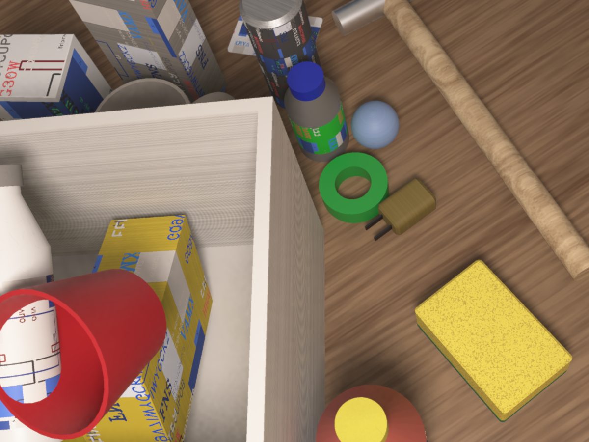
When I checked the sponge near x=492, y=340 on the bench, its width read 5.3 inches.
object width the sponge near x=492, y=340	5.3 inches.
